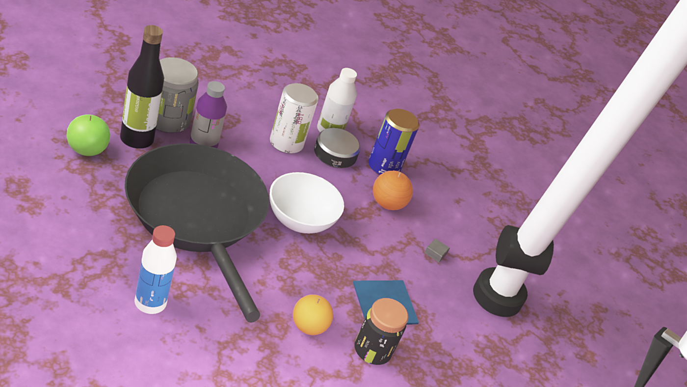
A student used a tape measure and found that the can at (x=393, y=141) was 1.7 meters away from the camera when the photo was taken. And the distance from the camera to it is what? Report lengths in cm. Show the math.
Distance from the camera ≈ 170.0 cm (from the question)
There's nothing to calculate: the depth is 170.0 cm.
